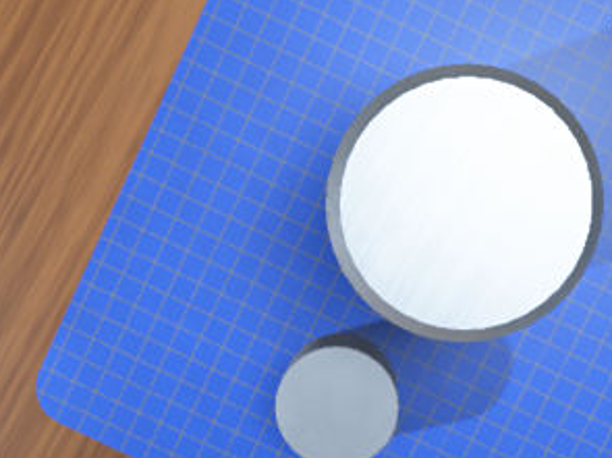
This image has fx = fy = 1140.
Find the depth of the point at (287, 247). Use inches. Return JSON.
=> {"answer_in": 16.3}
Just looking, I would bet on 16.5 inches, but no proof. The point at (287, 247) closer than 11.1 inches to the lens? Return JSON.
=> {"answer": false}
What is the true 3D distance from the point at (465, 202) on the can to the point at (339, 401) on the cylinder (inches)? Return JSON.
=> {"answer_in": 4.2}
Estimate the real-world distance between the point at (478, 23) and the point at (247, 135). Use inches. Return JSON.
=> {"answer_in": 3.6}
